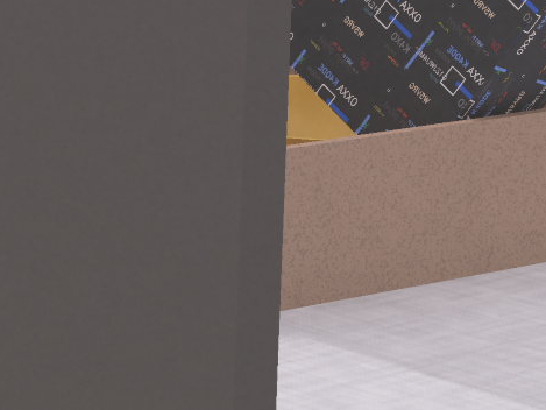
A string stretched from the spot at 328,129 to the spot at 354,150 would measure 0.27 m.
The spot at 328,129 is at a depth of 1.88 m.
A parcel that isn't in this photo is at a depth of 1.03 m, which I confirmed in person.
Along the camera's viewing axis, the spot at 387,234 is 1.64 m out.
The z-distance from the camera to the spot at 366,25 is 1.7 m.
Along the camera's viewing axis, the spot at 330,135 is 1.88 m out.
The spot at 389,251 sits 1.64 m from the camera.
